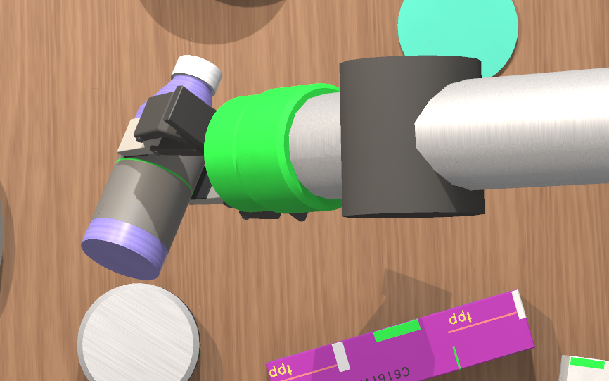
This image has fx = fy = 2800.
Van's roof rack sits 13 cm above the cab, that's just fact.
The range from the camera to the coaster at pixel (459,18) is 198 cm.
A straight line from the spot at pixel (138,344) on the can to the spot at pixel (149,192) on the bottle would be 26 cm long.
